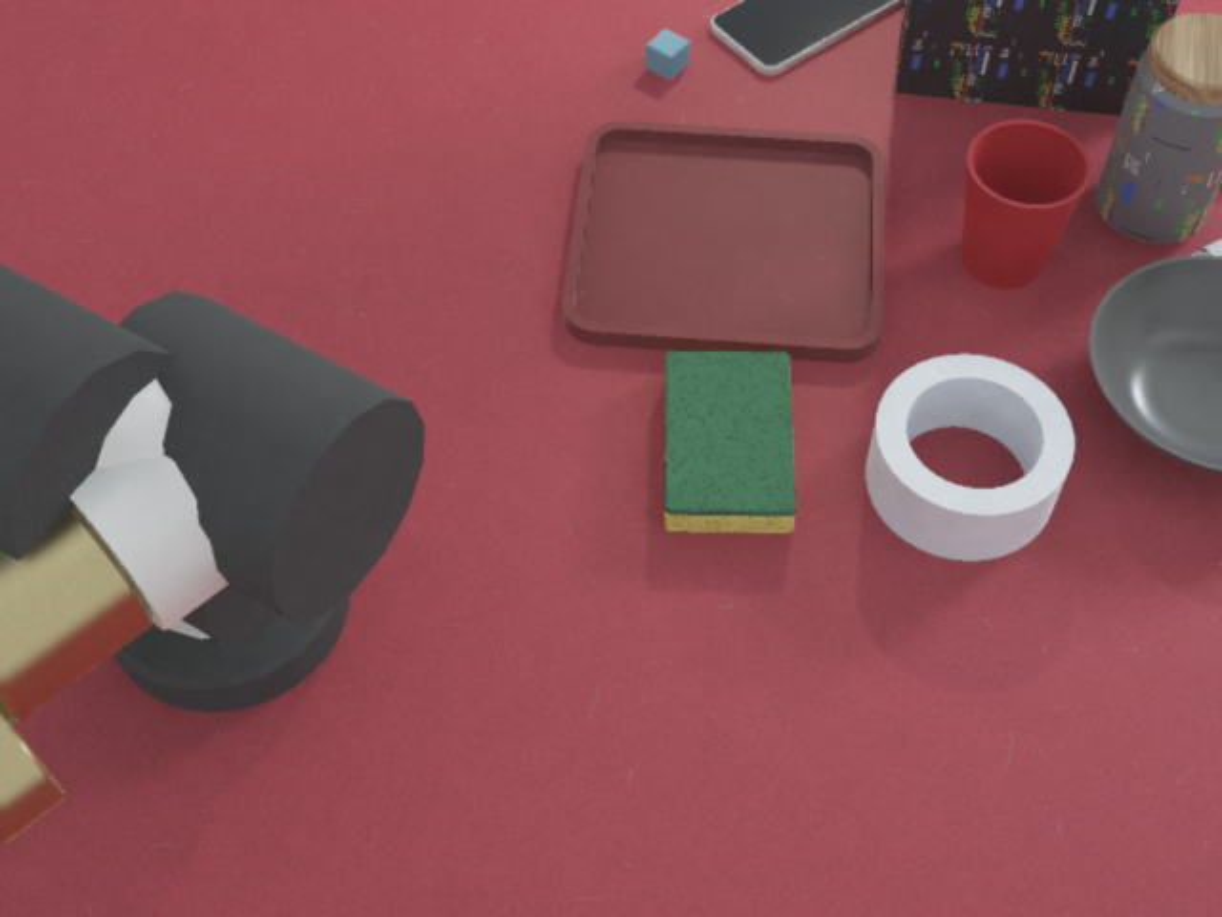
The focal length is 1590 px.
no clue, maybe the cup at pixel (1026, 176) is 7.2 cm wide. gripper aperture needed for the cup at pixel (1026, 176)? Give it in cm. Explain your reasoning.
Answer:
Depth ≈ 94.0 cm
Edge pixels: (966, 179), (1061, 227)
Span in the image = sqrt((1061 - 966)^2 + (227 - 179)^2) = 106 px
Physical span = depth * span in the image / focal length = 94.0 * 106 / 1590 = 6.3 cm
